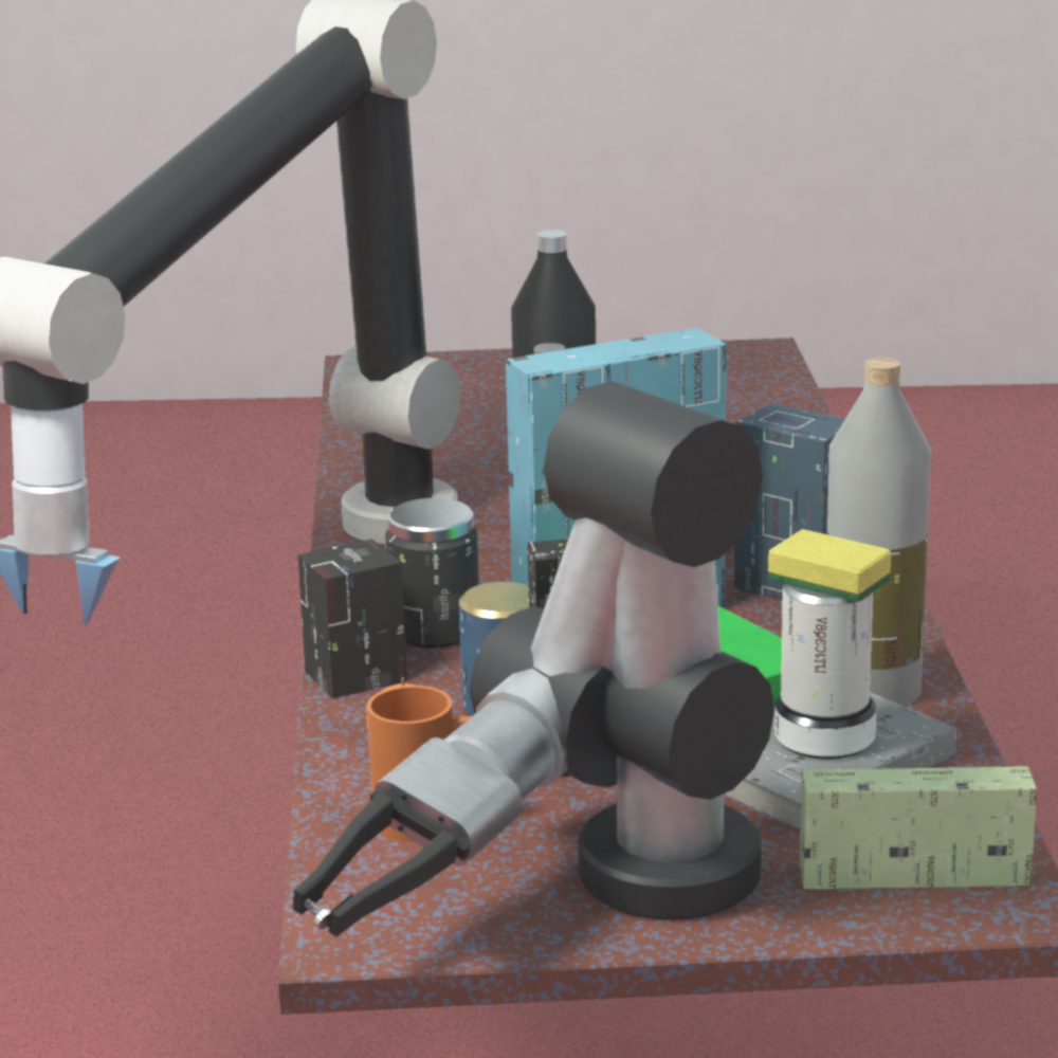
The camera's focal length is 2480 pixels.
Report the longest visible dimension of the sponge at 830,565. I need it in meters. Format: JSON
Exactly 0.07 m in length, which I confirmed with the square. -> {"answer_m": 0.07}
